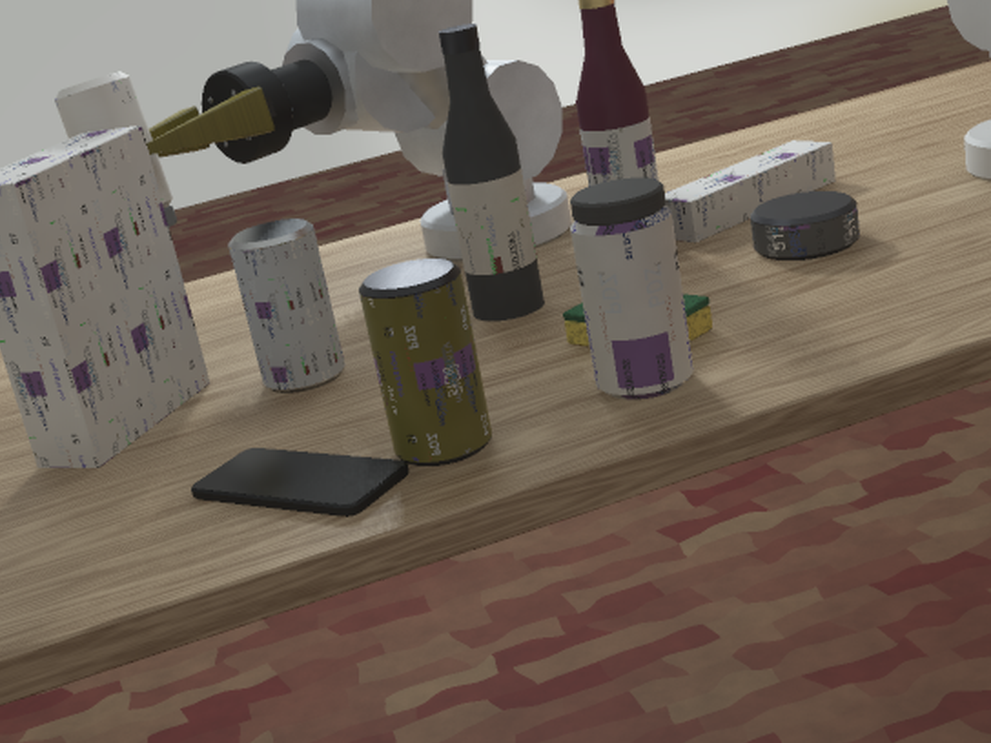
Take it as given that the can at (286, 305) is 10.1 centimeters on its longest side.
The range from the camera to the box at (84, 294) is 82.9 centimeters.
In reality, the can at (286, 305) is 5 centimeters wide.
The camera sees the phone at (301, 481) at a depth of 74.6 centimeters.
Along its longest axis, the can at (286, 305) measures 10.1 centimeters.
